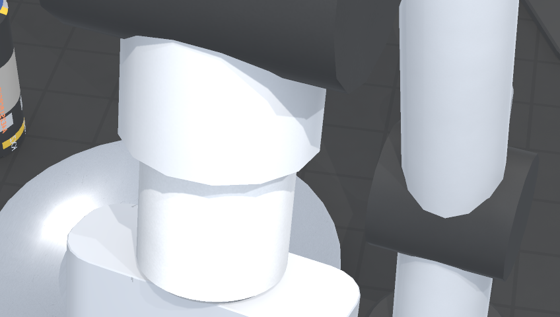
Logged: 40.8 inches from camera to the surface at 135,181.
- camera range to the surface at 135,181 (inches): 40.8
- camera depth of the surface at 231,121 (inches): 14.8
